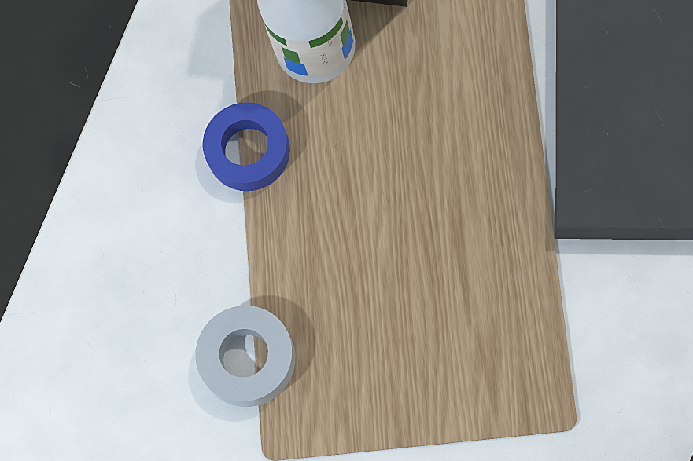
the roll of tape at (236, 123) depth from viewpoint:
134 cm
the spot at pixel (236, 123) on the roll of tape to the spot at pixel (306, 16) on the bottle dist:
11 cm
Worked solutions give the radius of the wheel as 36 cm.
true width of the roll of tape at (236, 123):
6 cm
